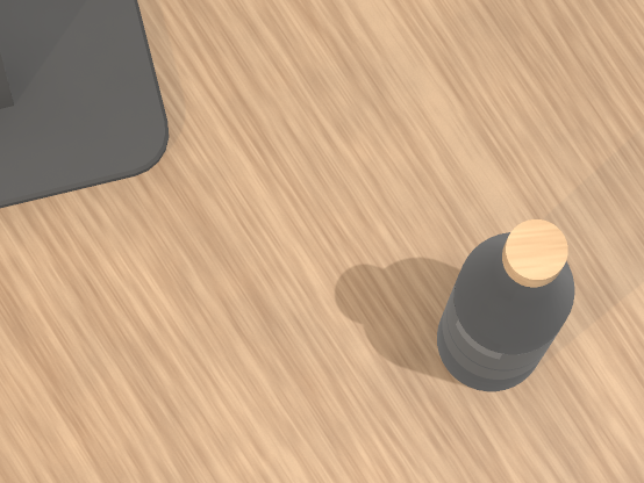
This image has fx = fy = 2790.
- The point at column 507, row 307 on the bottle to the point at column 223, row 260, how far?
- 0.23 m
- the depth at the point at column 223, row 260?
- 1.57 m
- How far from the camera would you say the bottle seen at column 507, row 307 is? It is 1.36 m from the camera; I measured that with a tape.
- 1.36 m
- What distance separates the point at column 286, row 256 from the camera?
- 1.53 m
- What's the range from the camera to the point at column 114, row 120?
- 1.54 m
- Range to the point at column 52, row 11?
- 1.55 m
